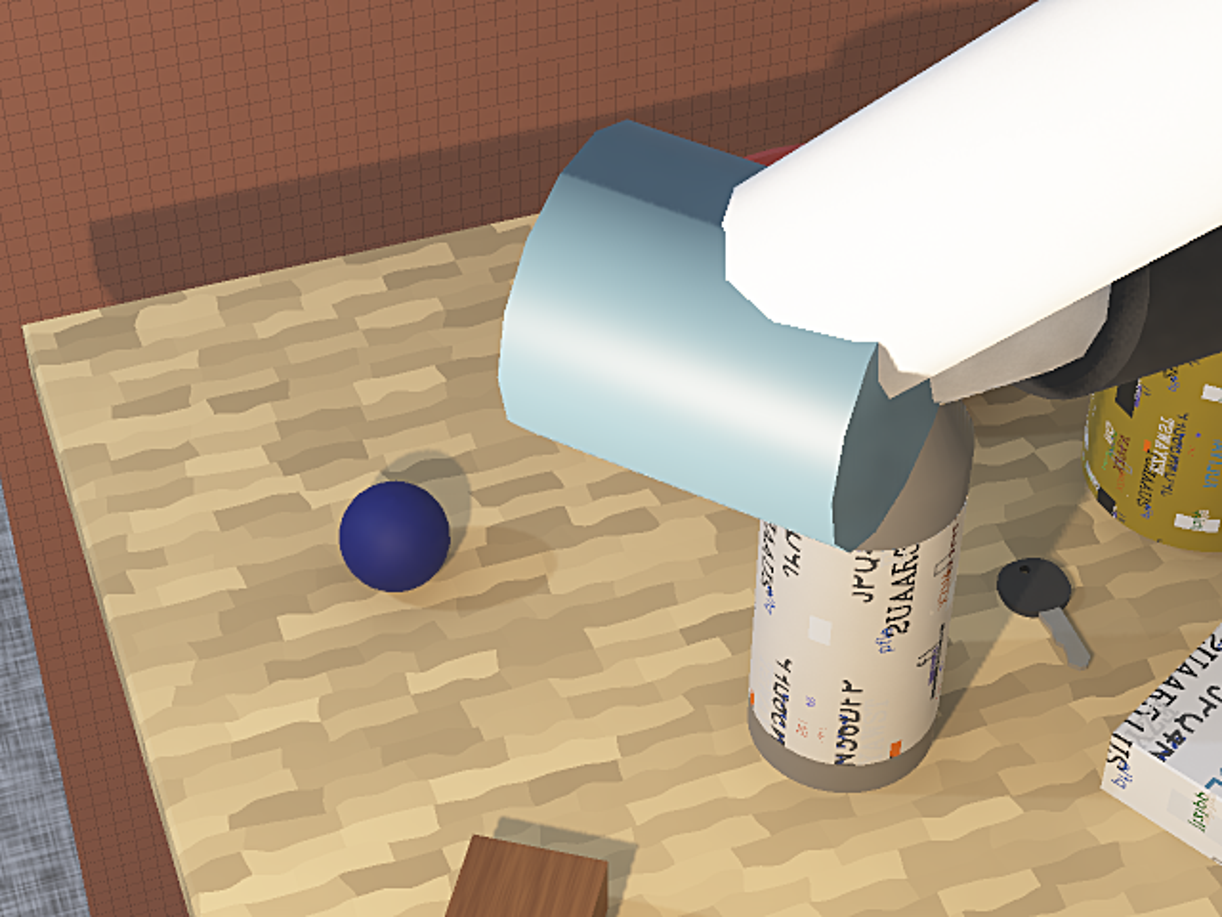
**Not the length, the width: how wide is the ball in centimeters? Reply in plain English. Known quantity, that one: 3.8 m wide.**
I think there's been a mix-up: it looks like 3.8 cm, not 3.8 m.

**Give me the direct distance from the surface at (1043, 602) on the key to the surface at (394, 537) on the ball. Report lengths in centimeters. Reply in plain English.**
They're about 23.3 cm apart.

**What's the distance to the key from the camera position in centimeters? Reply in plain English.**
That's 101.3 cm.

